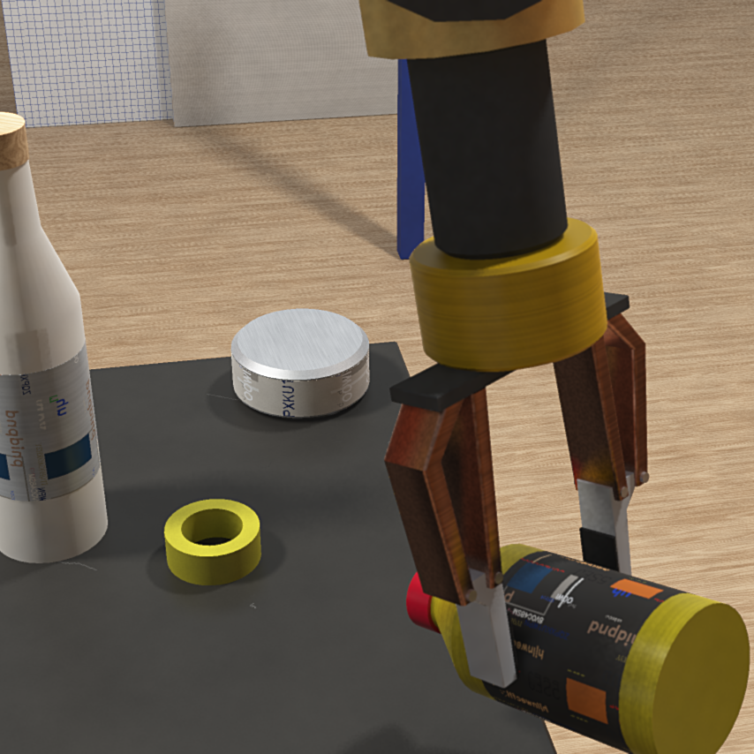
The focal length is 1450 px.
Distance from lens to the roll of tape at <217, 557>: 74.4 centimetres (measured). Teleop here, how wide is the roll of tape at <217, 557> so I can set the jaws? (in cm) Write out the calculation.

Distance = 74.4 cm (as stated)
Opposite edges: (166, 545), (259, 538)
Size in pixels = √((259 - 166)² + (545 - 538)²) = 93 px
True size = distance × size in pixels / focal length = 74.4 × 93 / 1450 = 4.8 cm
